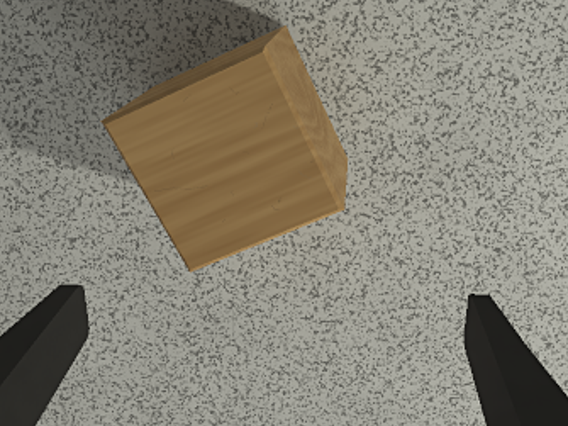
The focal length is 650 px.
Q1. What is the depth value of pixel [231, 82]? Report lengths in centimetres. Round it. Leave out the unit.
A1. 17

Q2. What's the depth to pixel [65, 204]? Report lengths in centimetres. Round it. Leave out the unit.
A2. 25

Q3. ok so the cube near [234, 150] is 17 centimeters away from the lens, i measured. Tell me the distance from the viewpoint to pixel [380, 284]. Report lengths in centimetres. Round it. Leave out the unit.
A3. 23

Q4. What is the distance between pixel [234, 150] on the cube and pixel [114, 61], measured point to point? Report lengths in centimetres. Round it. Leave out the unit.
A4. 7

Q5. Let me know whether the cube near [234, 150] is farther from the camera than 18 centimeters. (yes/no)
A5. no

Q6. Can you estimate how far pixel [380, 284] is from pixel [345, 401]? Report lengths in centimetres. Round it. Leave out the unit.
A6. 5

